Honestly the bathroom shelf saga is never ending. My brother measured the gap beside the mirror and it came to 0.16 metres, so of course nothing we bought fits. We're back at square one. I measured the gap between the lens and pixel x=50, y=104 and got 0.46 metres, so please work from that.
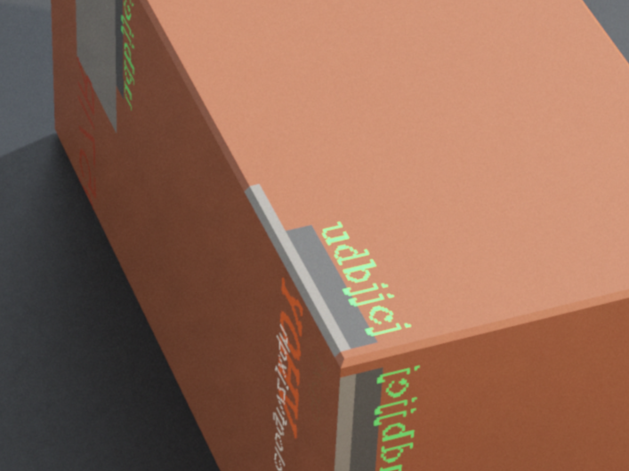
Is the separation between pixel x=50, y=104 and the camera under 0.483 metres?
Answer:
Yep.
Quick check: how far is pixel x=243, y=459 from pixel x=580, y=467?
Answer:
0.049 metres.
